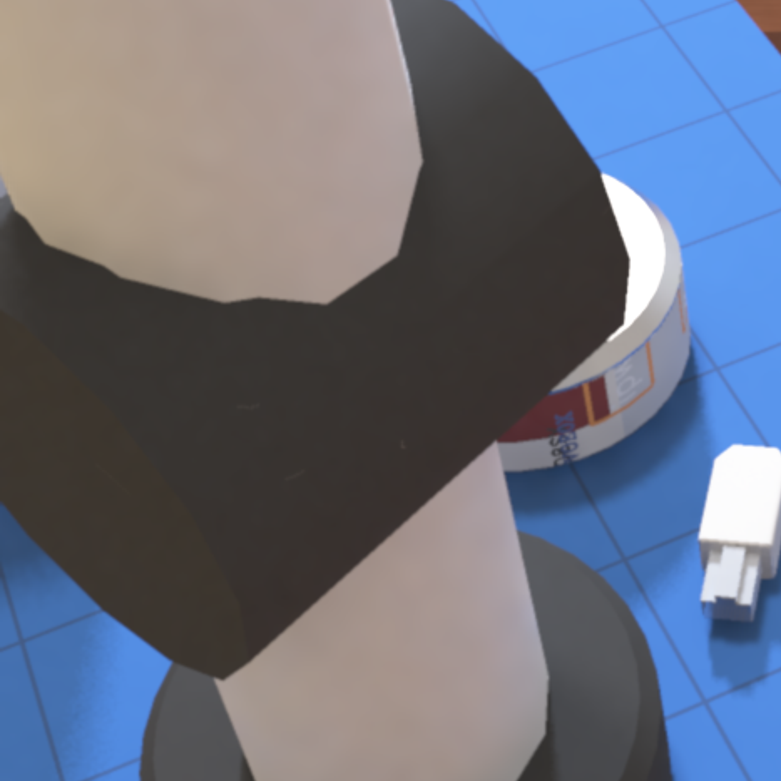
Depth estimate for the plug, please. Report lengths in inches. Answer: It's roughly 20.1 inches from the lens.
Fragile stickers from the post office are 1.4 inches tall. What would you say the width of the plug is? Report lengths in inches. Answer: About 0.7 inches across.
